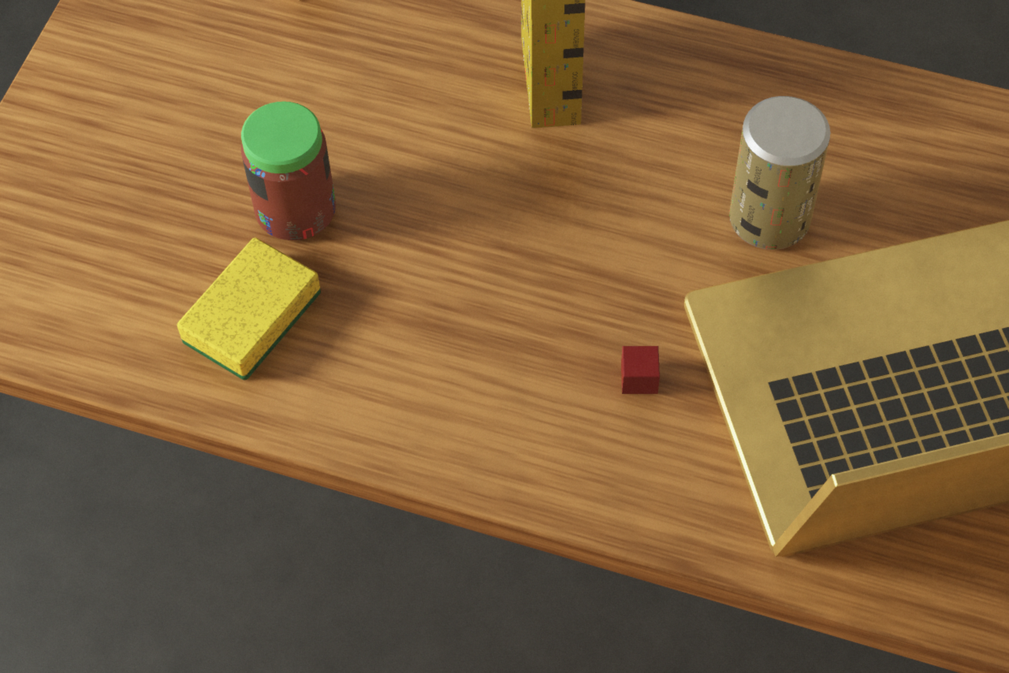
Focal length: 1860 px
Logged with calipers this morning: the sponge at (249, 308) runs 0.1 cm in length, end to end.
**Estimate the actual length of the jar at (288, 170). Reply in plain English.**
Probably 0.12m.

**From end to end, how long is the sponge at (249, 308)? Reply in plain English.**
I think there's been a mix-up: it looks like 0.1m, not 0.1 cm.

